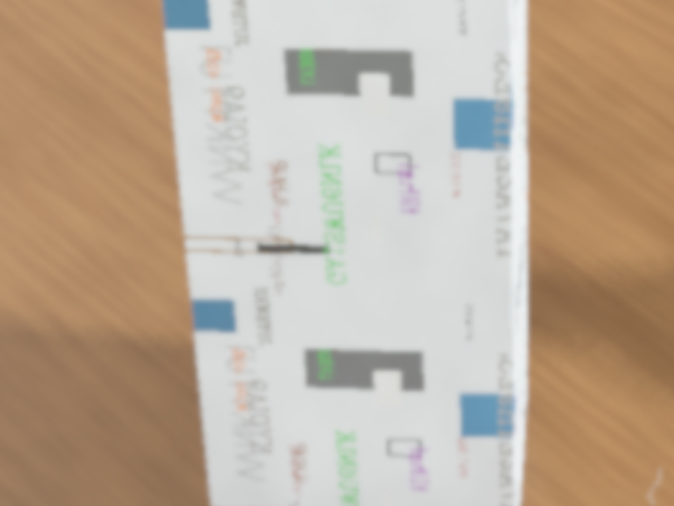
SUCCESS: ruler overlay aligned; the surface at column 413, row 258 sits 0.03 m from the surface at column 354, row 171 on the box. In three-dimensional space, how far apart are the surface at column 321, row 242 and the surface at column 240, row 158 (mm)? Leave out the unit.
32

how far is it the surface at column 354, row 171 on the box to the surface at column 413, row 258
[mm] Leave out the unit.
30

